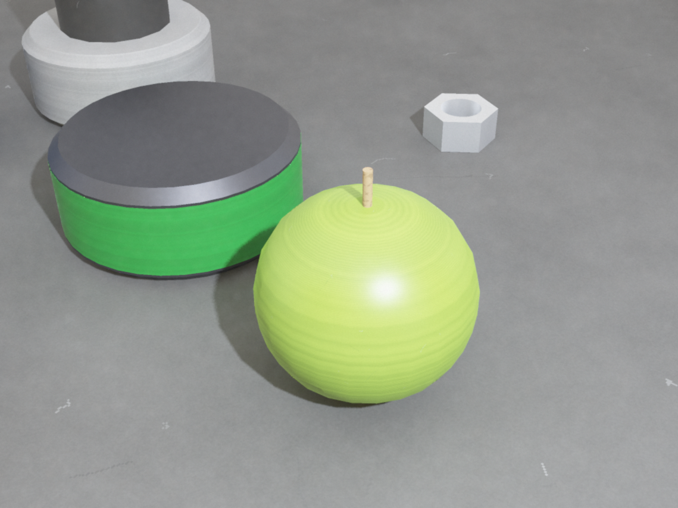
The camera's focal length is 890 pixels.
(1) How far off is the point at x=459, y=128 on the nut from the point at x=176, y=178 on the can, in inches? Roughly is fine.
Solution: 5
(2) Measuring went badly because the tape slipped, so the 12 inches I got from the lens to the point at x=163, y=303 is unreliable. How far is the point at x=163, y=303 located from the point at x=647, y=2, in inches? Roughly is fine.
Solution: 14
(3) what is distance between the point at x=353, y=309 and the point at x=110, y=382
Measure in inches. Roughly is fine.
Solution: 3
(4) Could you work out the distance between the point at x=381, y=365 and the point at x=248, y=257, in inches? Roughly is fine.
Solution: 4
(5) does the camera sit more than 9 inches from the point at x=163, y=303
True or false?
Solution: True
